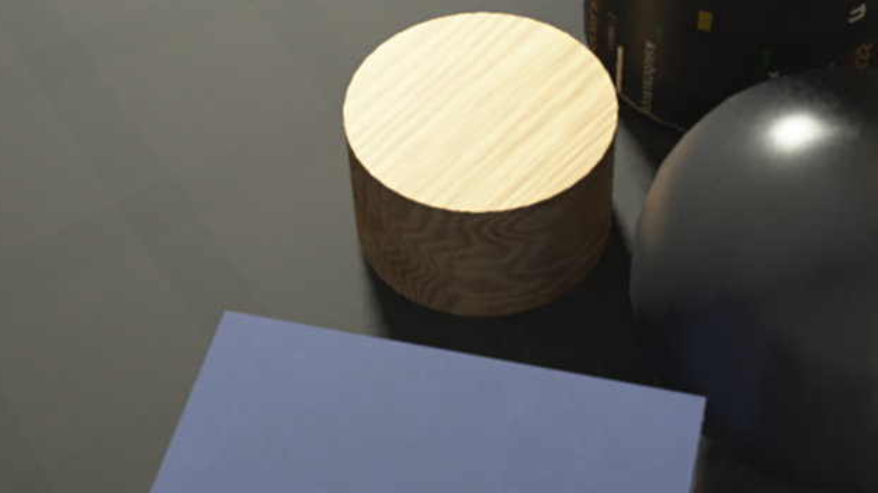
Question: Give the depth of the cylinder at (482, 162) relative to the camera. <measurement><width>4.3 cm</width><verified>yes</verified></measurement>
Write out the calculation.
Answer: Real size ≈ 4.3 cm (given)
Opposite edges: (350, 164), (613, 164)
Apparent size = 613 - 350 = 263 px
Focal length ≈ 1760 px
Depth = focal length × real size / apparent size = 1760 × 4.3 / 263 = 28.8 cm
